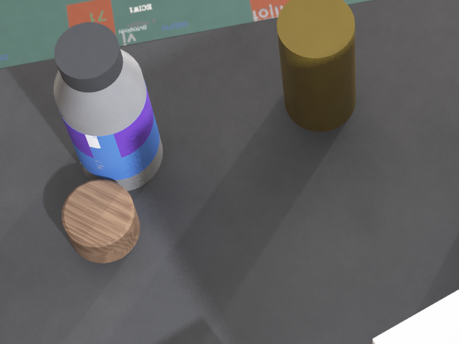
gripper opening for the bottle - 4.2cm
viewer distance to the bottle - 65.9cm
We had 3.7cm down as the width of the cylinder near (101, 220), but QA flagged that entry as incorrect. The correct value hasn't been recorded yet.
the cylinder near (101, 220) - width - 3.6cm
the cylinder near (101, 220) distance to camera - 69.8cm
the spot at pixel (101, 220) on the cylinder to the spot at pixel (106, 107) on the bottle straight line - 7cm
